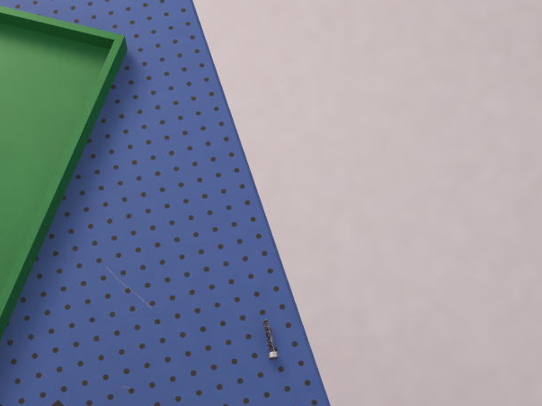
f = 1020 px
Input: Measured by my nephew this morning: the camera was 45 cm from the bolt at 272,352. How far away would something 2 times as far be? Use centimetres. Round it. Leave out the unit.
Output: 90
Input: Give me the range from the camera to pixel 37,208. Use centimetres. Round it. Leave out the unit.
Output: 49
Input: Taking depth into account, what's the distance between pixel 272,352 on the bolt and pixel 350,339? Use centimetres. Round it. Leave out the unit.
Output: 69
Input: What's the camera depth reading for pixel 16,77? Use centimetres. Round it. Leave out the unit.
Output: 52
